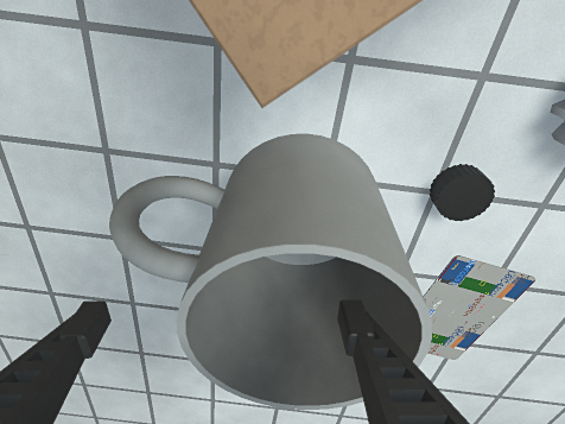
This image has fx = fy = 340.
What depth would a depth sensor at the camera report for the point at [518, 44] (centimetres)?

14

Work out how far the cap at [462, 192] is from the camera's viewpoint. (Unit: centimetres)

16

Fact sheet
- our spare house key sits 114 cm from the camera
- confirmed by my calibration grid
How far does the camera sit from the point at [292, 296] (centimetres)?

18

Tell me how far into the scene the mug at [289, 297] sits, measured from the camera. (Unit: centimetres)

18

